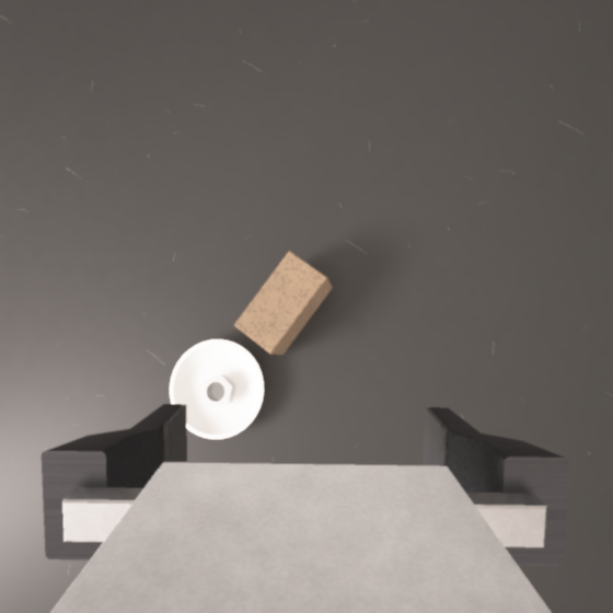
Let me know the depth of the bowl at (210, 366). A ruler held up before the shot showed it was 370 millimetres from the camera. 370 millimetres
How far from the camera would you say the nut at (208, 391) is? 359 millimetres
